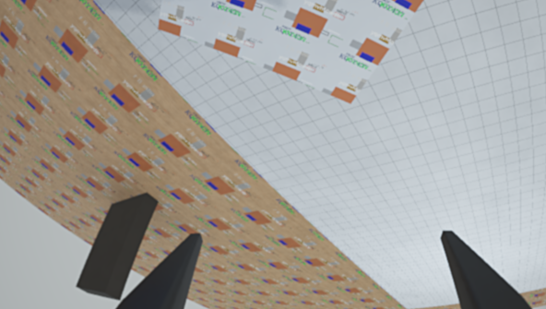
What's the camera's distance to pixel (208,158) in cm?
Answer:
about 171.2 centimetres
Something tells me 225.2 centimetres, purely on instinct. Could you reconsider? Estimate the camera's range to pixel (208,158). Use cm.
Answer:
about 171.2 centimetres
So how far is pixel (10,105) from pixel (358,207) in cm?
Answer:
about 243 centimetres
